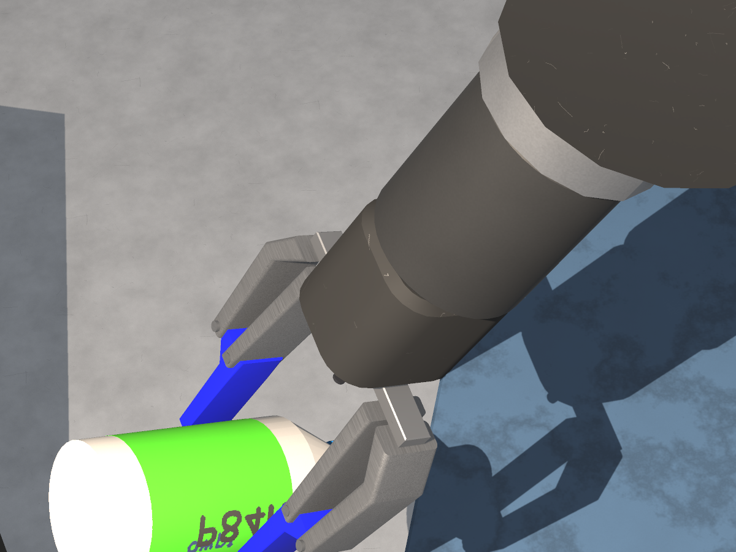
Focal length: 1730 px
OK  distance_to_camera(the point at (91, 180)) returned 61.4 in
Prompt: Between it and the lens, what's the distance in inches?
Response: 61.4 in

